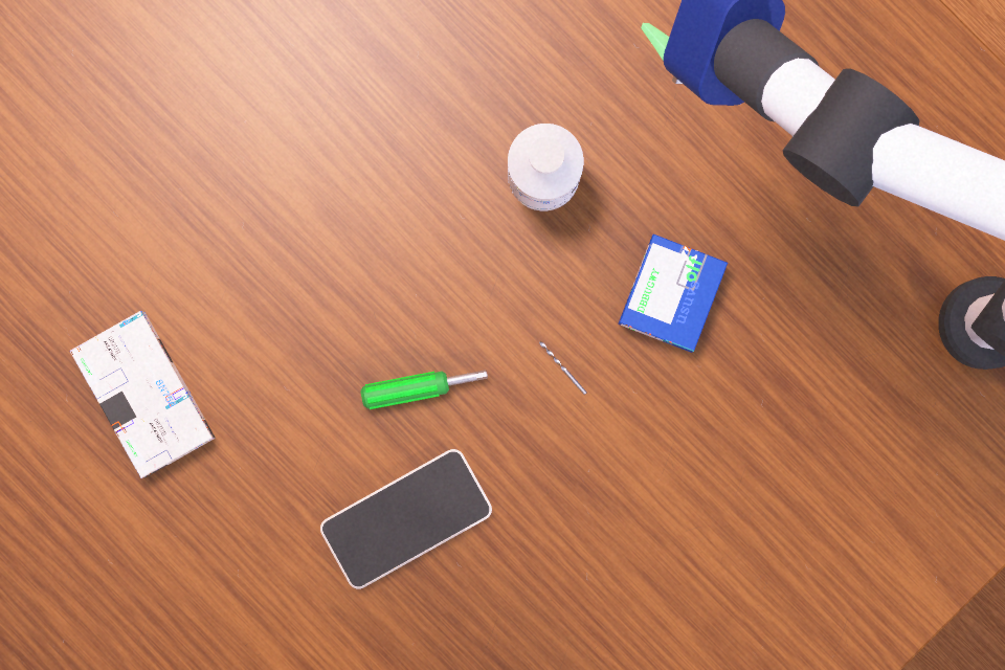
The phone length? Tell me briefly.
Estimated 0.14 metres.
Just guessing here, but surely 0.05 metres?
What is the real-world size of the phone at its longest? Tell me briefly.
0.14 metres, roughly.
